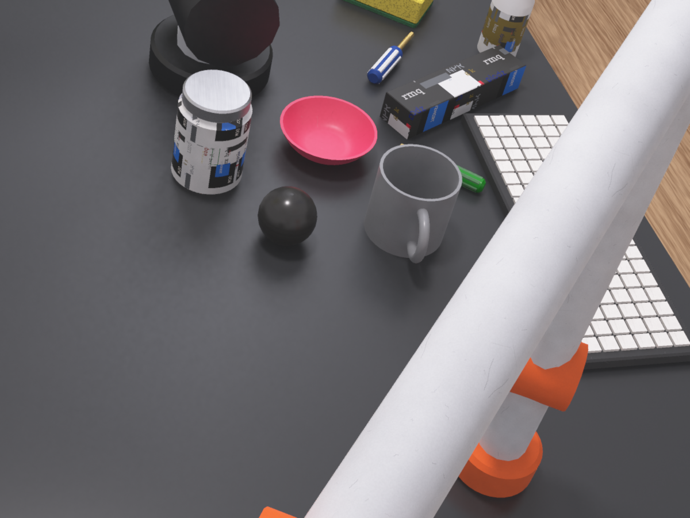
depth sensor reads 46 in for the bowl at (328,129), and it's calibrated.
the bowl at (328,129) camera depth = 46 in
